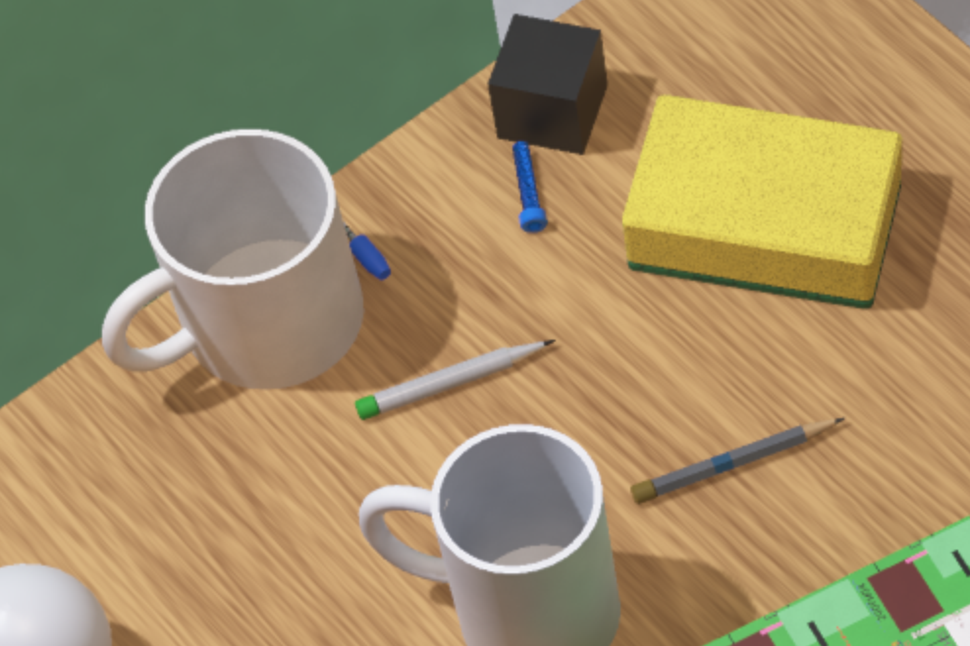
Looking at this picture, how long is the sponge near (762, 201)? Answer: ~0.12 metres
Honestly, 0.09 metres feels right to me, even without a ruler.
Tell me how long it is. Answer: ~0.12 metres
